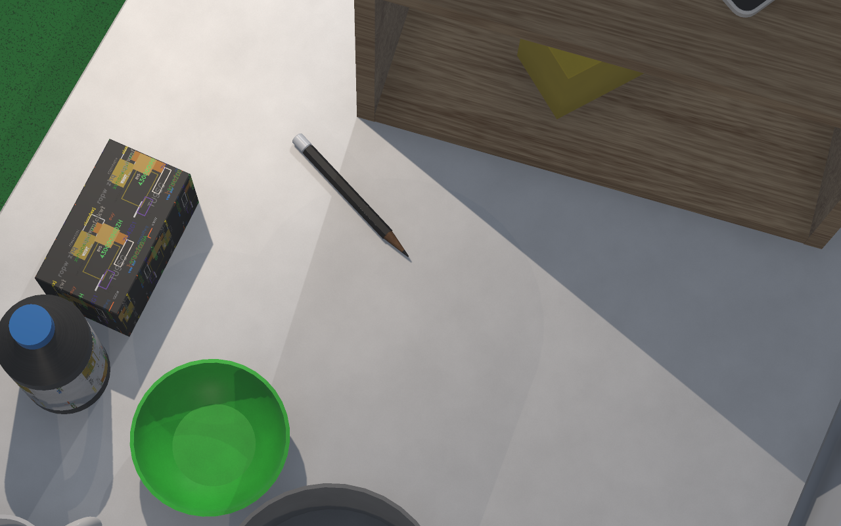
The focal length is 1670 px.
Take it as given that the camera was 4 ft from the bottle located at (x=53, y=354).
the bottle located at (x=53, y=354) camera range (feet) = 4
